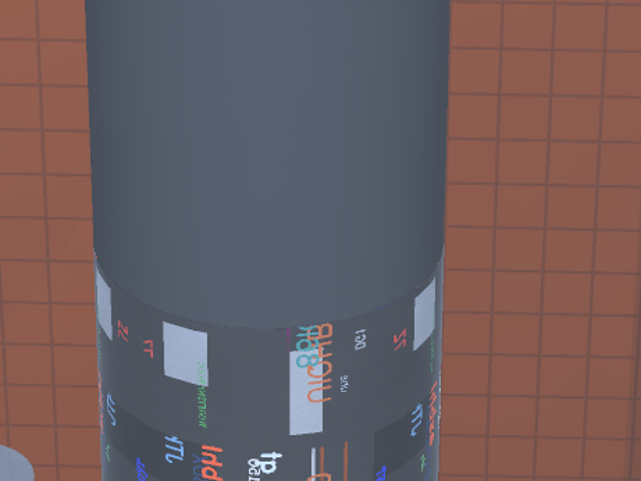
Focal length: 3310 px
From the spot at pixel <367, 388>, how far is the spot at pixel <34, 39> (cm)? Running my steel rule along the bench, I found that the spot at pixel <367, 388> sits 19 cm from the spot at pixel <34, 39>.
19 cm
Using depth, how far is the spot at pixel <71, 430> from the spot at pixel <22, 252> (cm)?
6 cm
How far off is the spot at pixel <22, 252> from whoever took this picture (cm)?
99 cm
